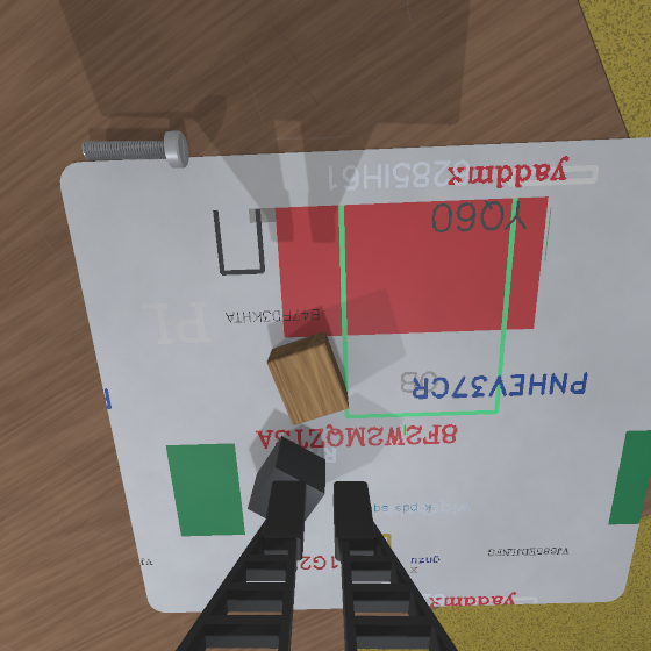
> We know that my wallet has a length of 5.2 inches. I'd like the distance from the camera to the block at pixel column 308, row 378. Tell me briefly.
I'd say 7.7 inches.
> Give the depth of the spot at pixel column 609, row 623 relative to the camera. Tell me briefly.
I'd say 52.1 inches.
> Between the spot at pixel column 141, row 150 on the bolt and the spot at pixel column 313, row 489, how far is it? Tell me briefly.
They're about 7.1 inches apart.
